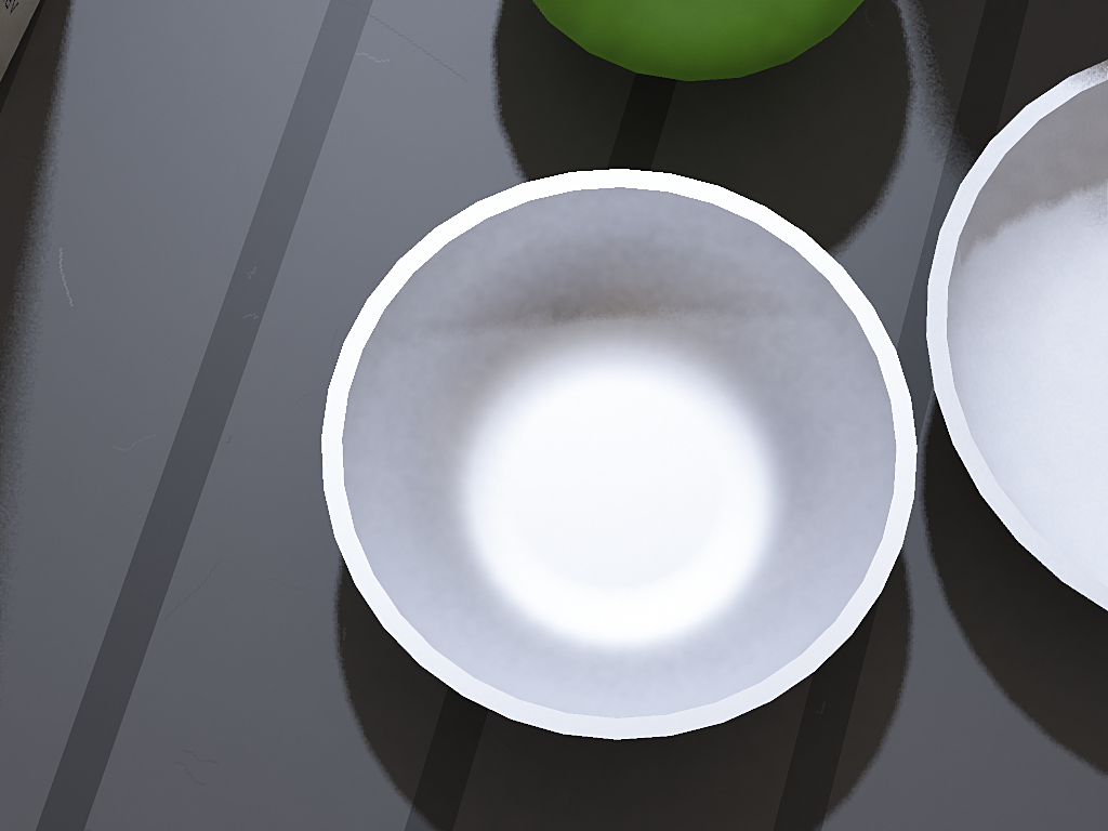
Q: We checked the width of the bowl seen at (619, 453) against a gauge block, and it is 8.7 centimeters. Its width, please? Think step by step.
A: Physical size ~ 8.7 cm (given)
There's nothing to calculate: the width is 8.7 cm.
